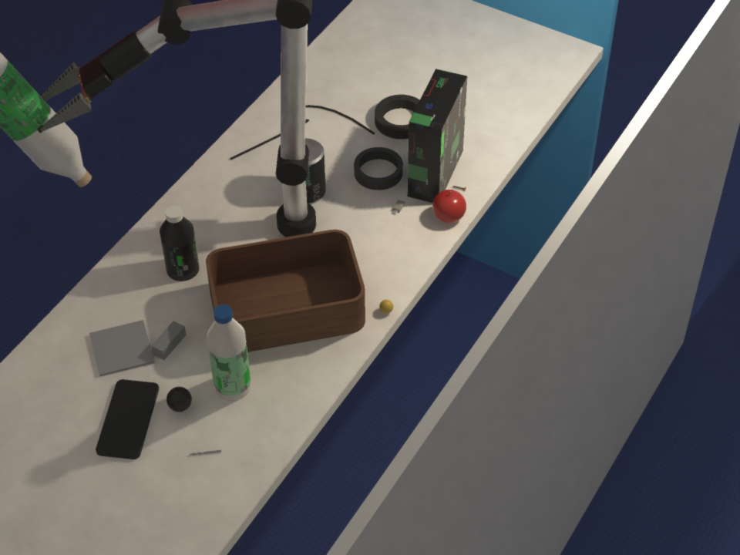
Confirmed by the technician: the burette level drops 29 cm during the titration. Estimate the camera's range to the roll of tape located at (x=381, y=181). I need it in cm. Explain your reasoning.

Real span: about 9.4 cm
Edges: (354, 168), (402, 168)
Span in the image = 402 - 354 = 48 px
Focal length: about 1410 px
Depth = focal length * real span / span in the image = 1410 * 9.4 / 48 = 276.1 cm
